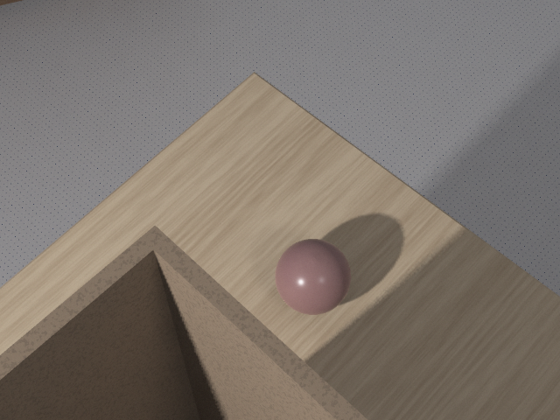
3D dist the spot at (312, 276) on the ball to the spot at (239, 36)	1.242 m
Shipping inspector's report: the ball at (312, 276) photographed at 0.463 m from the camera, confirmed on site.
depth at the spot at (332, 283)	0.465 m
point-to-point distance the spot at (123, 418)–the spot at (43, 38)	1.422 m
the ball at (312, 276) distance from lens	0.463 m
